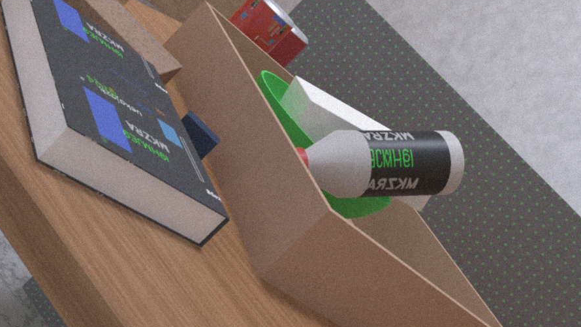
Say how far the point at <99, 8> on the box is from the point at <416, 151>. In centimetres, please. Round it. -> 32 cm
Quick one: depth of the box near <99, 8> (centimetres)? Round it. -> 70 cm
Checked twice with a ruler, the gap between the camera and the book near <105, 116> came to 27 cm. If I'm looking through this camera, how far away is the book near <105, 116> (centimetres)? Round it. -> 27 cm
